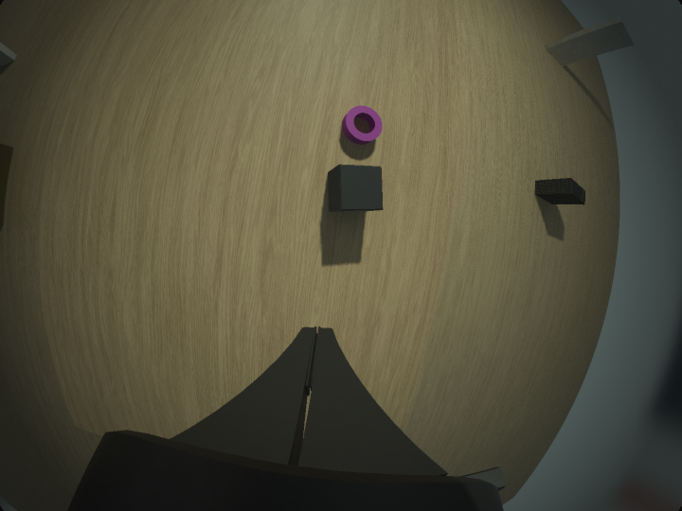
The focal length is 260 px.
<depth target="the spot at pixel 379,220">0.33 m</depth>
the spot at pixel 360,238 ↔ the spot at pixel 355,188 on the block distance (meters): 0.08
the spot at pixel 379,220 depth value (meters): 0.33
